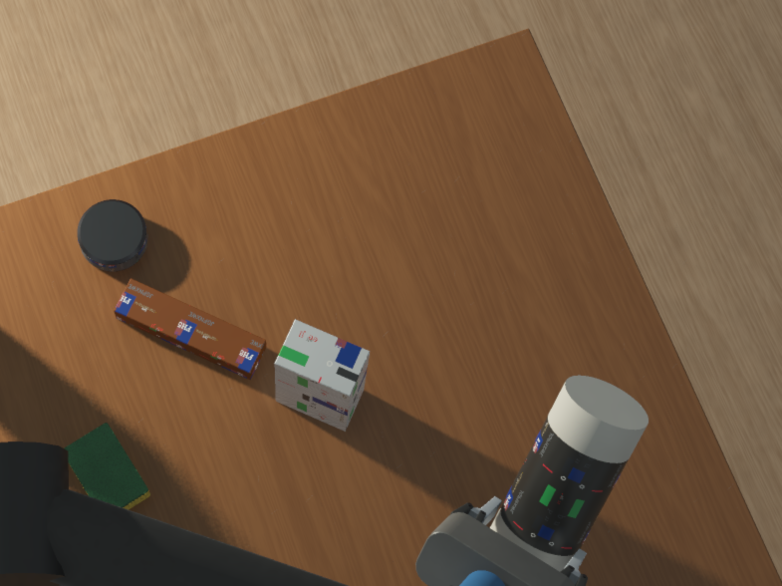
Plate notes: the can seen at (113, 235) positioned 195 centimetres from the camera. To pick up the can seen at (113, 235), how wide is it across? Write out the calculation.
Distance from the camera = 195.0 cm (as stated)
Edges: (79, 246), (145, 224)
Apparent size = sqrt((145 - 79)^2 + (246 - 224)^2) = 70 px
Focal length ≈ 1760 px
True size = distance from the camera * apparent size / focal length = 195.0 * 70 / 1760 = 7.8 cm
